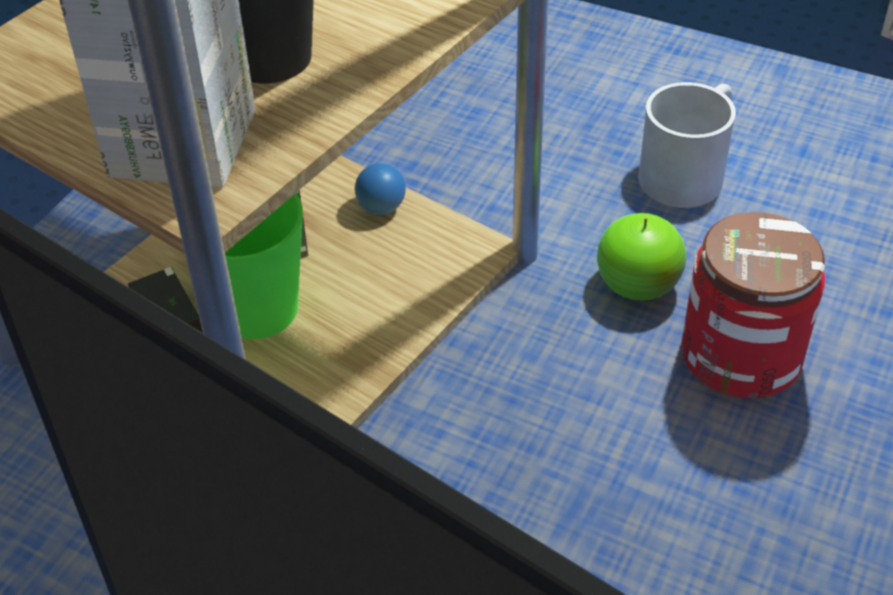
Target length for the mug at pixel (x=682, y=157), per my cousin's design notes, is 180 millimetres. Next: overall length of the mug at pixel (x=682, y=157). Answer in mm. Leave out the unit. 105
